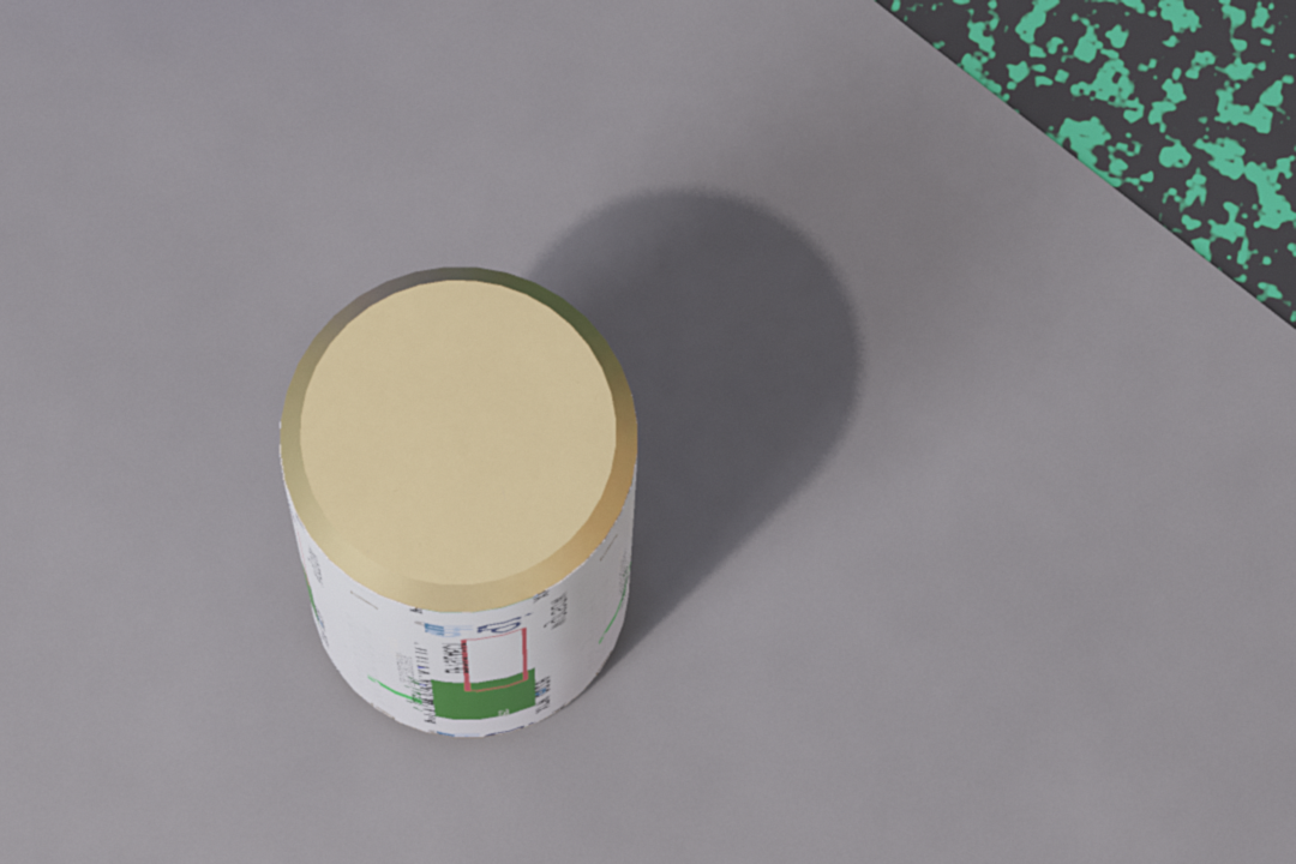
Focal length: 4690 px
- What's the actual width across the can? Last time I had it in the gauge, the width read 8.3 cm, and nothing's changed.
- 8.3 cm
